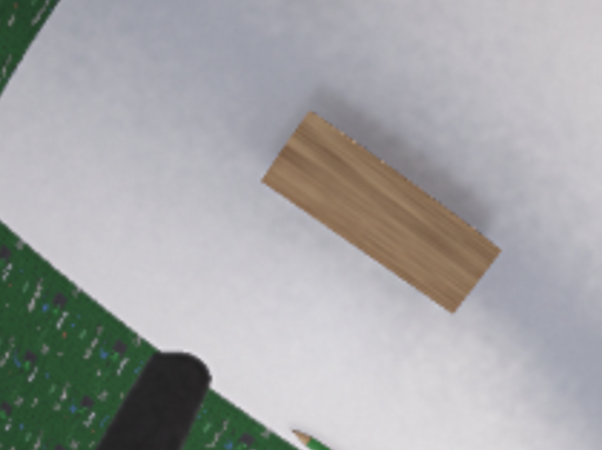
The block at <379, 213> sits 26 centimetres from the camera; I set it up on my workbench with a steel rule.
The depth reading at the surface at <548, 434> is 31 centimetres.
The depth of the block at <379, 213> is 26 centimetres.
